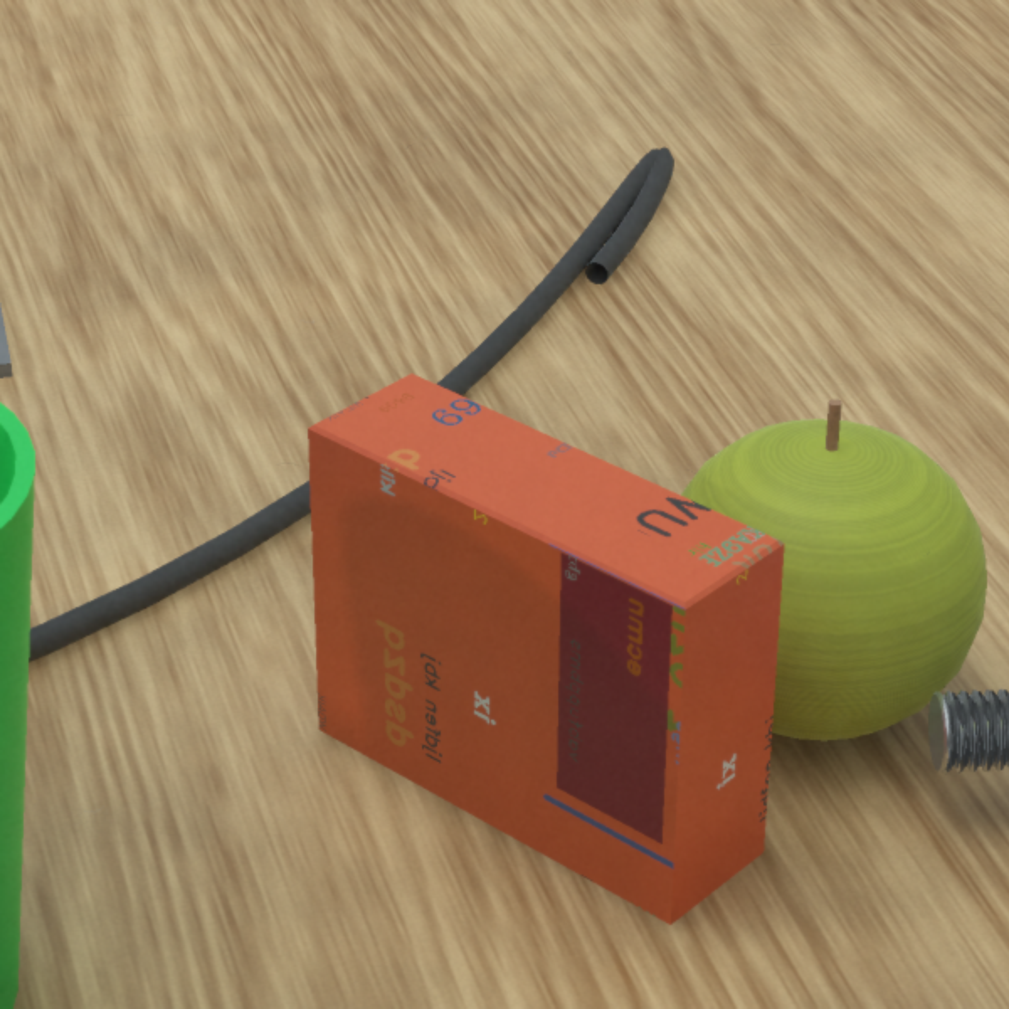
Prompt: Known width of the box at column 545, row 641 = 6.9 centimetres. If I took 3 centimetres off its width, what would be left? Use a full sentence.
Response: It works out to 3.9 centimetres.

